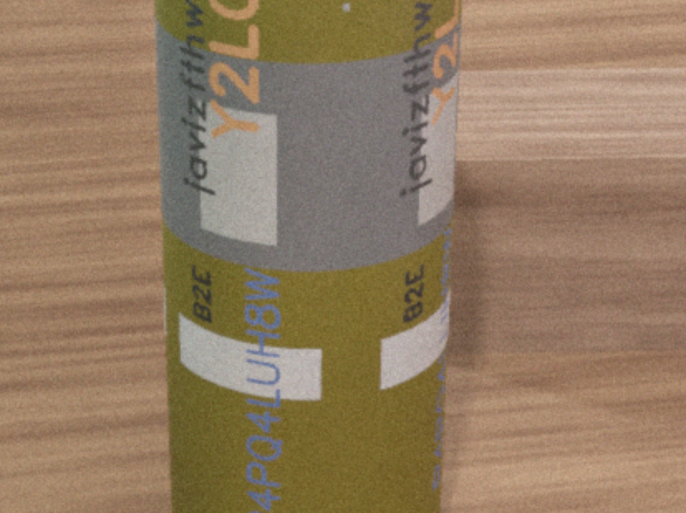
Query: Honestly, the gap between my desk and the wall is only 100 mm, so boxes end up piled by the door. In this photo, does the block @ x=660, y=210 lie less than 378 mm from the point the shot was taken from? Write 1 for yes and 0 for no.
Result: 0
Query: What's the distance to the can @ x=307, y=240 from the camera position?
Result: 339 mm or so.
